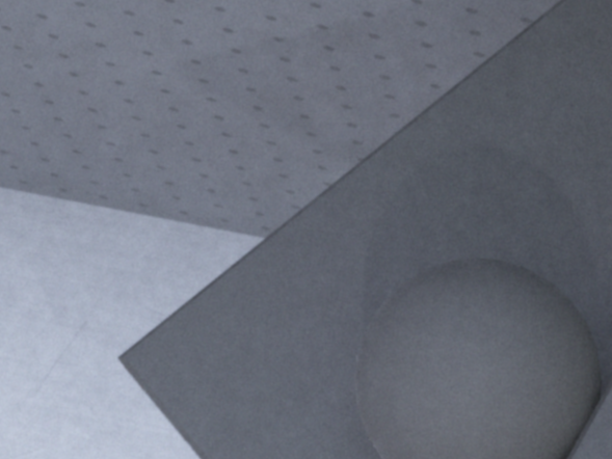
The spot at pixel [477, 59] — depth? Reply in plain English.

Its depth is about 21.9 inches.

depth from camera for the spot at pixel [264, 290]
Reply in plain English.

Approximately 18.8 inches.

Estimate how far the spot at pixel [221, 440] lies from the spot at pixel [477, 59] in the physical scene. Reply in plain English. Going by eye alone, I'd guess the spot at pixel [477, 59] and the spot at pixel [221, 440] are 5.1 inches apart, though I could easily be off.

Estimated: 4.8 inches.

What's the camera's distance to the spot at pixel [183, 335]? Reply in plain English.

I'd estimate 18.7 inches.

